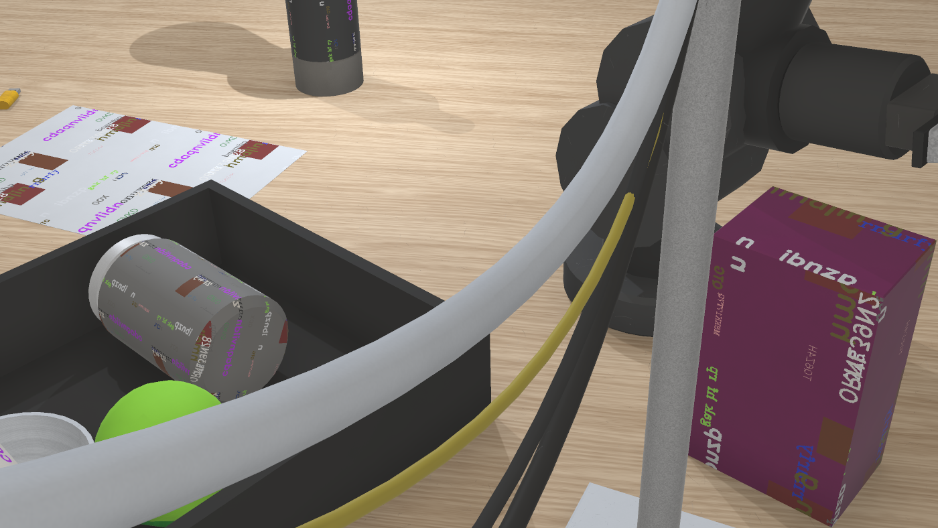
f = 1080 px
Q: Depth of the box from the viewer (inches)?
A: 23.5 inches
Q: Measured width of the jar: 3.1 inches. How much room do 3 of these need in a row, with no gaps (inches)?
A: 9.3 inches
